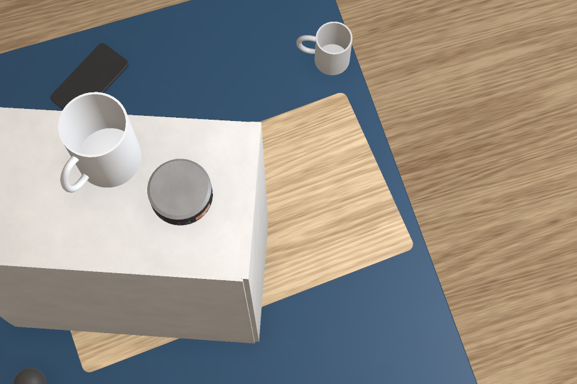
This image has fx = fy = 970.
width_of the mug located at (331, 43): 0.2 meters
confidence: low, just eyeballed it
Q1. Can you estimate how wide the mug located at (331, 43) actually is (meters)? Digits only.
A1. 0.09

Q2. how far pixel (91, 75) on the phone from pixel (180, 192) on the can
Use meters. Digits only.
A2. 0.68

